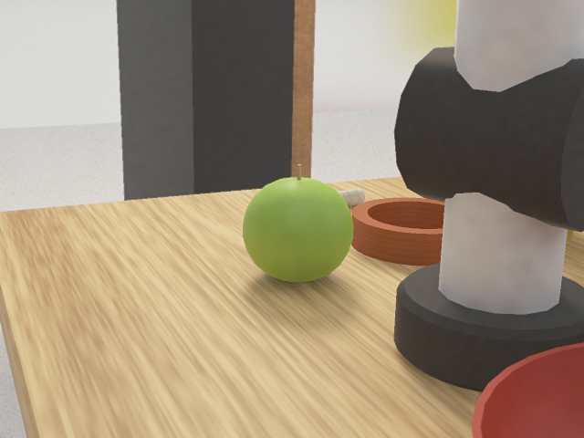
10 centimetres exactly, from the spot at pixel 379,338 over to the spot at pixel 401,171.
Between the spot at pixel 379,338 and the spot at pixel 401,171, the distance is 10 centimetres.
